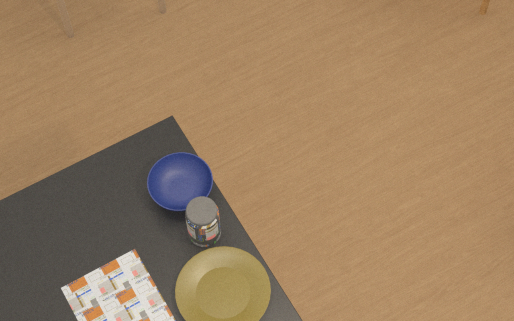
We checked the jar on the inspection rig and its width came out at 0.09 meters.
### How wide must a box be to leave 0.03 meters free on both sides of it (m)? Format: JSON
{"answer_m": 0.15}

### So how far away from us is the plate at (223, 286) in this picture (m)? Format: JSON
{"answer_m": 2.7}

